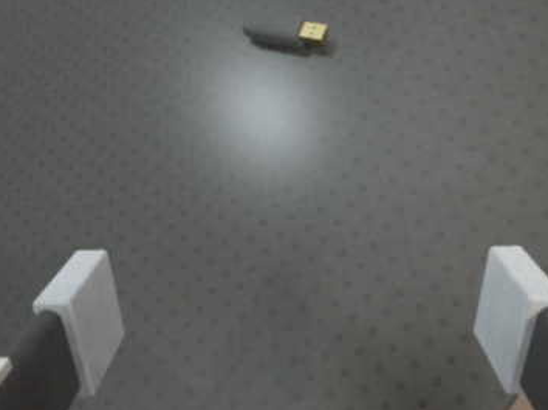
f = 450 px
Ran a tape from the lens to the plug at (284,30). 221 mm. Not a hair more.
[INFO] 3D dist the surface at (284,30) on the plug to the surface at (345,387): 165 mm
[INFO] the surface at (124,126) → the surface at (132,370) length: 127 mm
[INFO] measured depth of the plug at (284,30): 221 mm
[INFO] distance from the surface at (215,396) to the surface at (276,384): 27 mm
